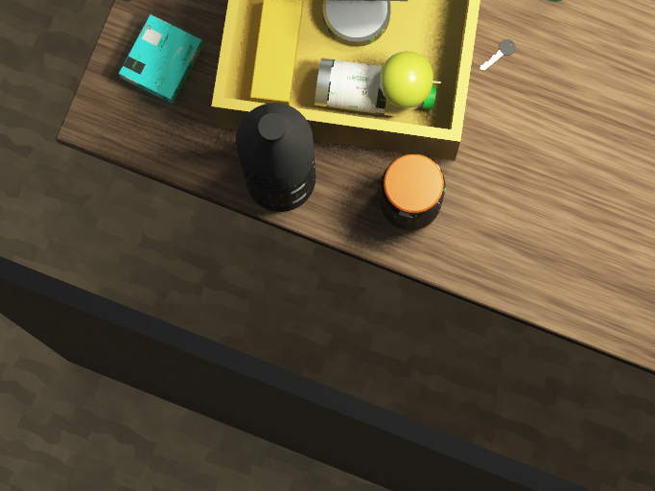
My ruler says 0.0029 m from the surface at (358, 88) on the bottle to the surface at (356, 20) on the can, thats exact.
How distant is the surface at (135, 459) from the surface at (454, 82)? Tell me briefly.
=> About 1.07 m.
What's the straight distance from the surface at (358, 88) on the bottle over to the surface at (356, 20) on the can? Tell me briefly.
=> I think there's been a mix-up: it looks like 0.09 m, not 0.0029 m.
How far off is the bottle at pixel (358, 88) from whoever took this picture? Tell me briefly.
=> Approximately 2.56 m.
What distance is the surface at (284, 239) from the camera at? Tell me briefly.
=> Around 3.45 m.
